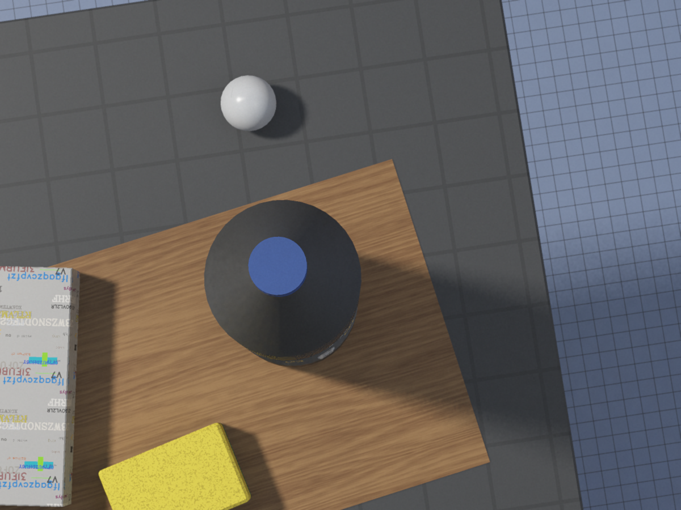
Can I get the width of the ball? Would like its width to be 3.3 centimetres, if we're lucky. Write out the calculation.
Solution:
Depth ≈ 116.2 cm
Edge pixels: (221, 103), (276, 103)
Apparent size = 276 − 221 = 55 px
Focal length ≈ 1690 px
Actual size = depth × apparent size ÷ focal length = 116.2 × 55 ÷ 1690 = 3.8 cm
